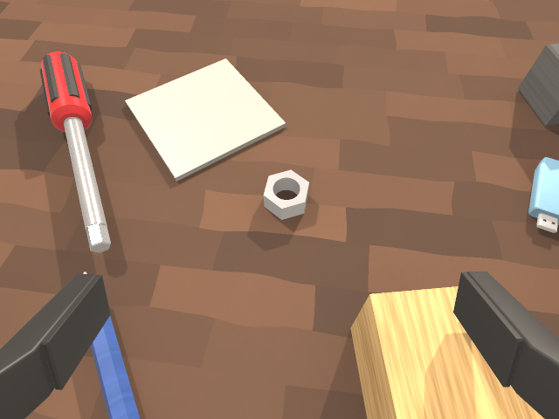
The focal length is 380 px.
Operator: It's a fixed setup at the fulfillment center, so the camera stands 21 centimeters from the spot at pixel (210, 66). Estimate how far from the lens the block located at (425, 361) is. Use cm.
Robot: About 9.8 centimeters.
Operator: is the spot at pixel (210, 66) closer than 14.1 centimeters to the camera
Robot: No.
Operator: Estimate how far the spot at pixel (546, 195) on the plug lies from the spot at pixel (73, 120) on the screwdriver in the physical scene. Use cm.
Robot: About 20.9 centimeters.
